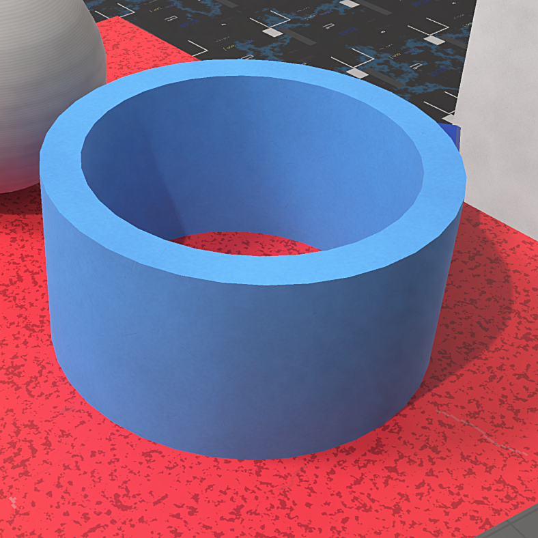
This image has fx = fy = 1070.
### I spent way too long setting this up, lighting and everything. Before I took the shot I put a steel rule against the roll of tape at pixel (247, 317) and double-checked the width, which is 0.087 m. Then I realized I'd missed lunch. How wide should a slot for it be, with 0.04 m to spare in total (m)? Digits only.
0.127

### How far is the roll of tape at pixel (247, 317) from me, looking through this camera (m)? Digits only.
0.207

